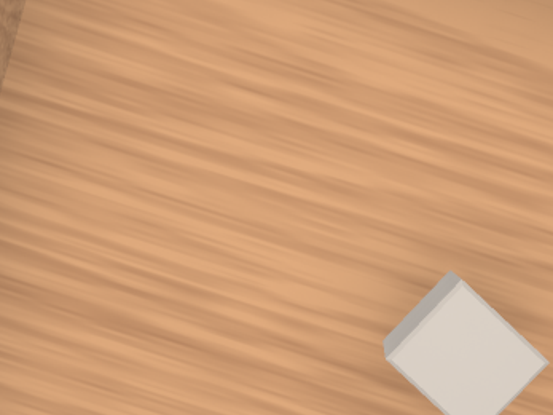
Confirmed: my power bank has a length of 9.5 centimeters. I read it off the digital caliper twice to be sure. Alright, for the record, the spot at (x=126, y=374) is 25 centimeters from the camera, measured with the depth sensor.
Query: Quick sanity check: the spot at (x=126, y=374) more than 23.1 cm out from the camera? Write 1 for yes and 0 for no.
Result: 1
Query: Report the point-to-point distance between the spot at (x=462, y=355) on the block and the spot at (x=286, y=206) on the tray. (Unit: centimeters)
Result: 8
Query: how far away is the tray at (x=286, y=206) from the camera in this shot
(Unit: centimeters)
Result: 24.2
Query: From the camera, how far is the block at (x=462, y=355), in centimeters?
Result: 20.5
